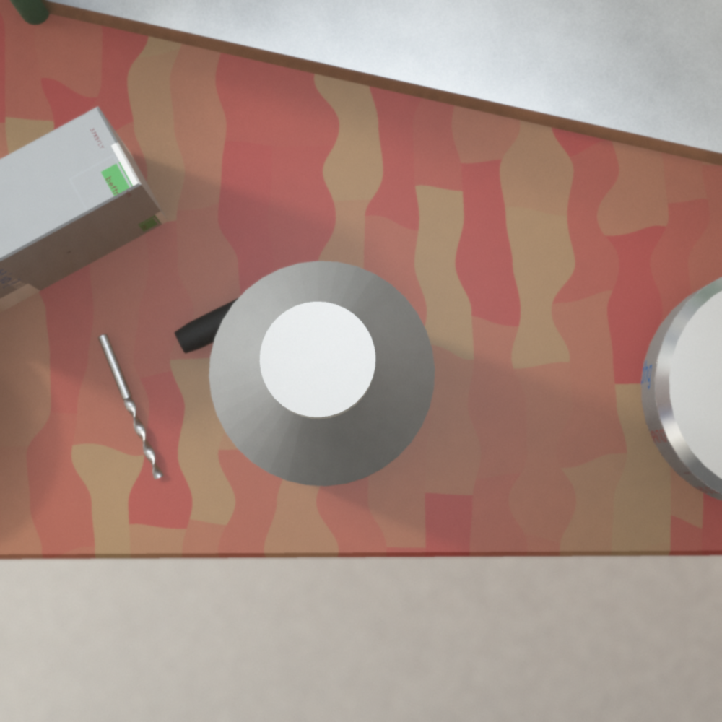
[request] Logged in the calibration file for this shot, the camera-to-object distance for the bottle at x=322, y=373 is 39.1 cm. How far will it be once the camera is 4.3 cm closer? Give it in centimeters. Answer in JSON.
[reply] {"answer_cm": 34.8}
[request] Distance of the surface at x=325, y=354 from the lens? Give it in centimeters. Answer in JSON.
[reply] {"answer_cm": 39.1}
